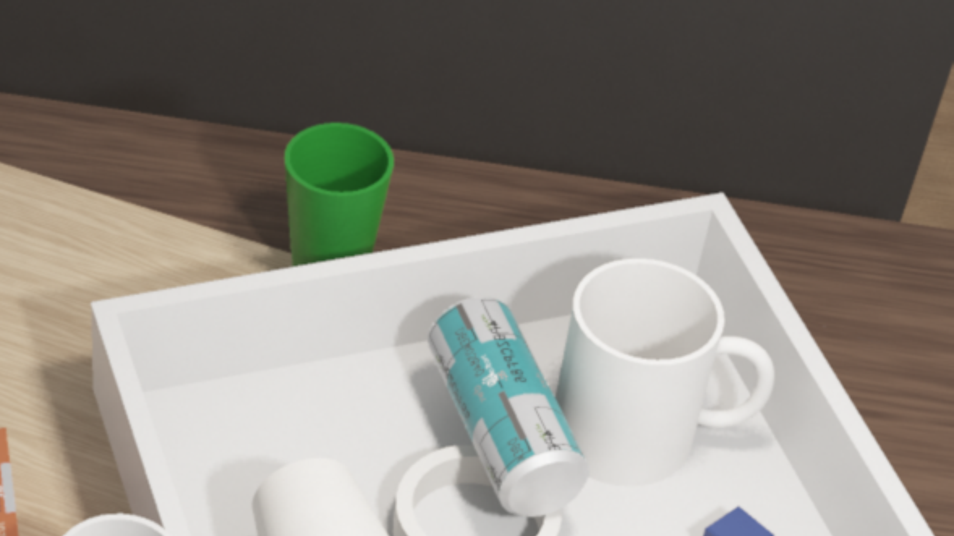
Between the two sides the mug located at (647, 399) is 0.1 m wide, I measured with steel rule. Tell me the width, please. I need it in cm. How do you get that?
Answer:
True span = 10.0 cm (given)
So the width is 10.0 cm.
